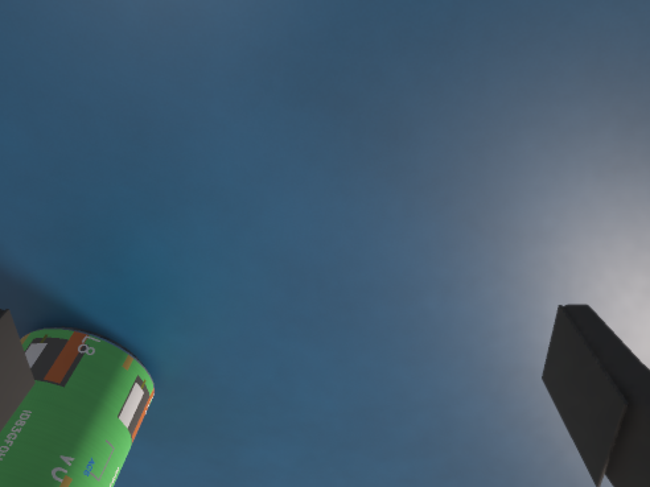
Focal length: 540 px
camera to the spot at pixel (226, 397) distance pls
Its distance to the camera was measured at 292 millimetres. 292 millimetres
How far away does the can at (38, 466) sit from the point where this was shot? approximately 217 millimetres
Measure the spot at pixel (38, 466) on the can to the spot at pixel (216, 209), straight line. approximately 127 millimetres
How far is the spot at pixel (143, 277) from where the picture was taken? approximately 238 millimetres
